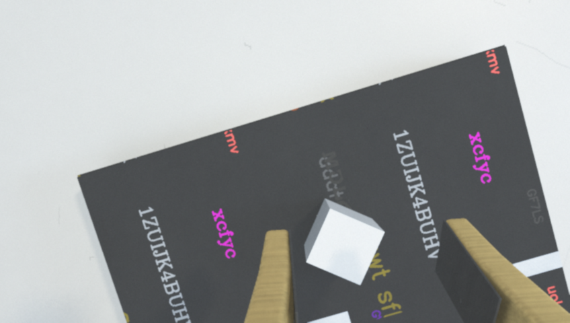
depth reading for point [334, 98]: 20.3 cm
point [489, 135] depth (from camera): 20.3 cm
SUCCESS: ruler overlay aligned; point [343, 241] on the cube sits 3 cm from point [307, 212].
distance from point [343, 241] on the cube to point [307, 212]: 3 cm
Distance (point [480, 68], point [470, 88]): 1 cm
